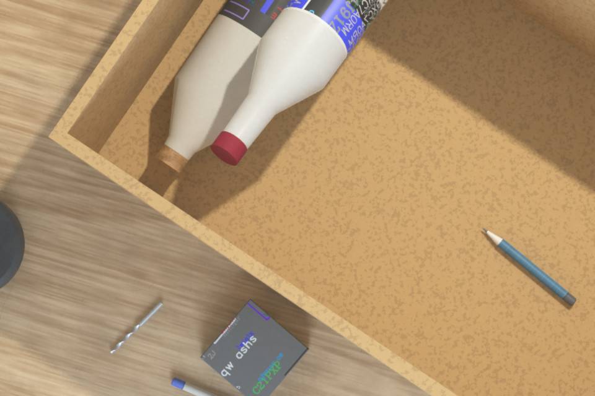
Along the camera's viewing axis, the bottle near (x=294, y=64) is 1.5 m out.
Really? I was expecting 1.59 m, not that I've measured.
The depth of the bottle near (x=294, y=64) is 1.5 m.
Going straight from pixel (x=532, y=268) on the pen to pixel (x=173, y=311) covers 0.37 m.
